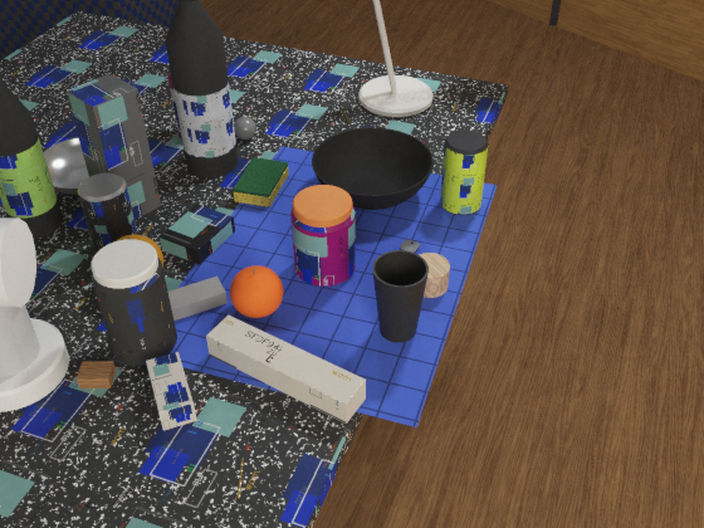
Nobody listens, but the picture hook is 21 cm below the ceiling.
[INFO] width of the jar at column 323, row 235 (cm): 8
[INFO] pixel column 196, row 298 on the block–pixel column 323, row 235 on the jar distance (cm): 19
